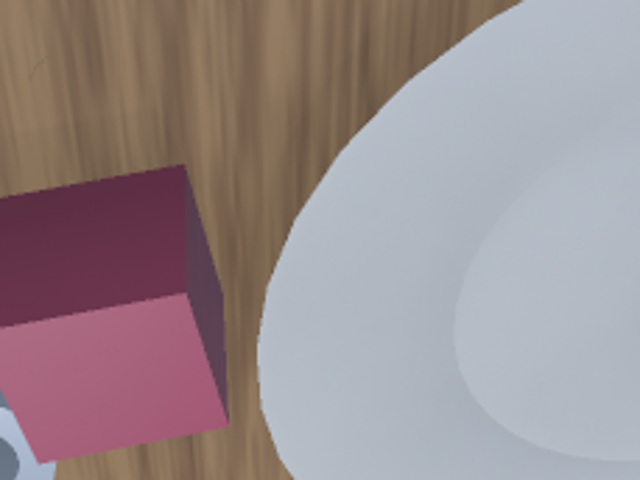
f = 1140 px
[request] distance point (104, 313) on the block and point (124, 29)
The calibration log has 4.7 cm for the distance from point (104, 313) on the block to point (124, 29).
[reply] 4.7 cm.
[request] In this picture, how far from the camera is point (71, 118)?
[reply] About 20.1 cm.
